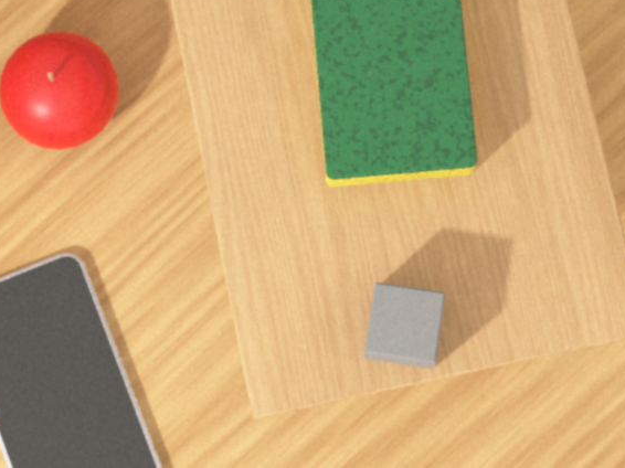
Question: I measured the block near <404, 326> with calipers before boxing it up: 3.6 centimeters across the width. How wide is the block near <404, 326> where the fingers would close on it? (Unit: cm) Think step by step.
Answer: Actual size = 3.6 cm (from the question)
There's nothing to calculate: the width is 3.6 cm.
